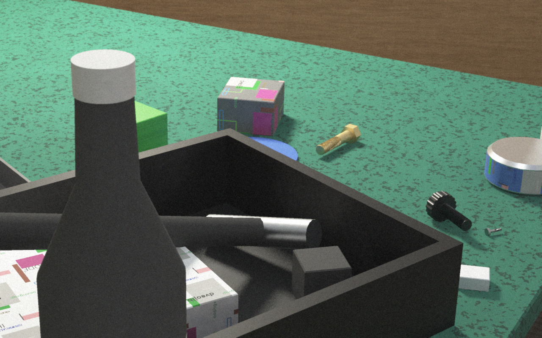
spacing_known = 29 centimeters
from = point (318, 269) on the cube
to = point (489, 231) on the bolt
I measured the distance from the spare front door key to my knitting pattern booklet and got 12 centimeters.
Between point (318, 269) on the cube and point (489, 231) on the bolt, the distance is 29 centimeters.
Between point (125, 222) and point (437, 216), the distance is 72 centimeters.
